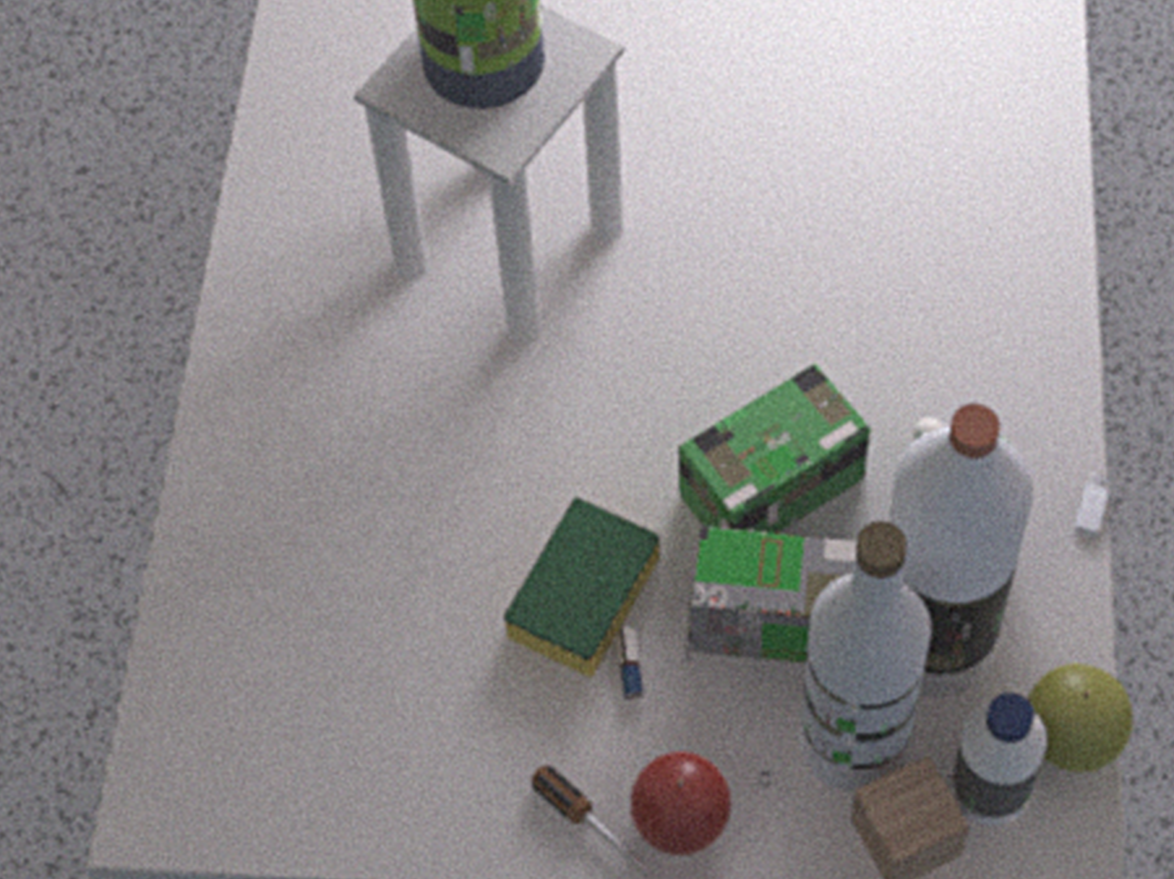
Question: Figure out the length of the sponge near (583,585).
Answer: About 0.11 metres.

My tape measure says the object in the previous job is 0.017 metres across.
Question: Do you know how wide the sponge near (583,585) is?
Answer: About 0.08 metres.

